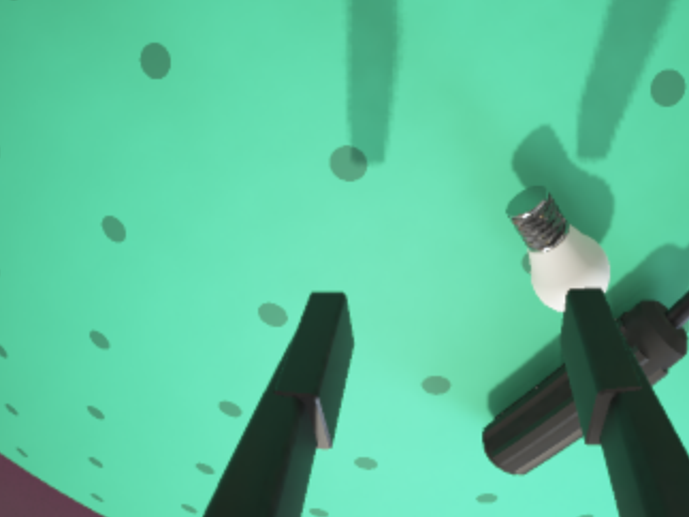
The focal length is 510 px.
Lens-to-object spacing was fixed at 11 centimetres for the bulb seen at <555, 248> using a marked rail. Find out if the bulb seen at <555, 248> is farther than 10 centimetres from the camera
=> yes
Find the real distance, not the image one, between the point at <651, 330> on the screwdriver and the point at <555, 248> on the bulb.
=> roughly 4 centimetres
